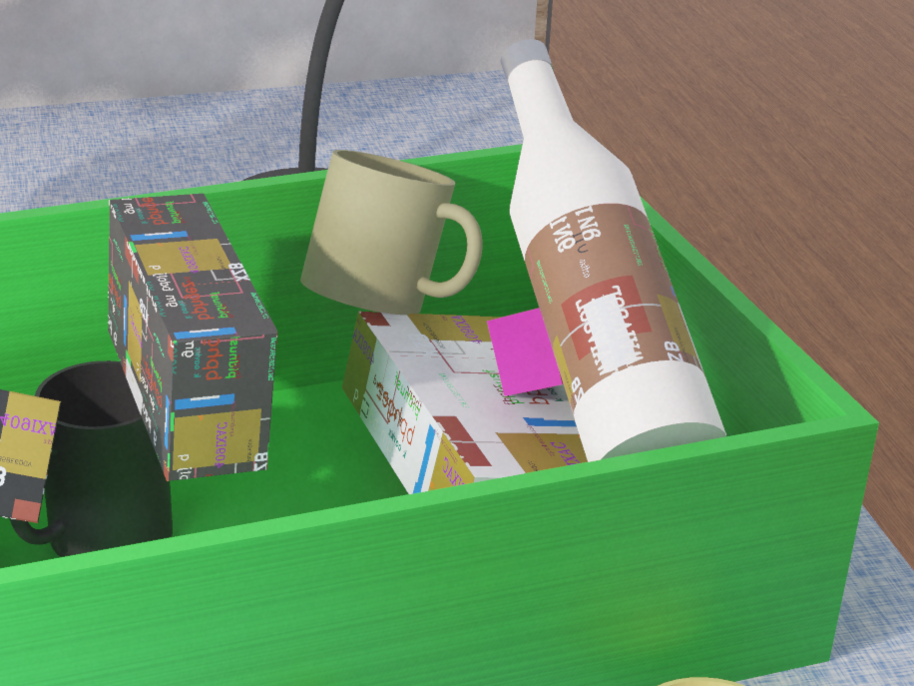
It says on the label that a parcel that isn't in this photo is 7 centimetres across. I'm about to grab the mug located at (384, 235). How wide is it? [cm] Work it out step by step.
Distance from the camera ≈ 115.2 cm
Edges: (317, 218), (480, 259)
Apparent size = √((480 - 317)² + (259 - 218)²) = 168 px
Focal length ≈ 1760 px
Physical size = distance from the camera × apparent size / focal length = 115.2 × 168 / 1760 = 11.0 cm
